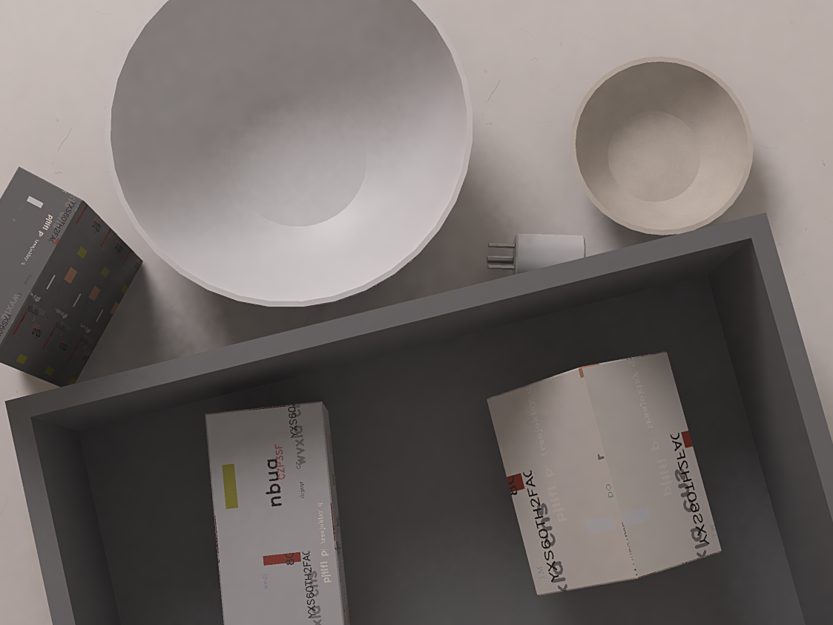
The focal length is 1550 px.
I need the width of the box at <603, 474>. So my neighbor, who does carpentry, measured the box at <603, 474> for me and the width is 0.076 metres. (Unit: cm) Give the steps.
Physical size = 7.6 cm (as stated)
So the width is 7.6 cm.
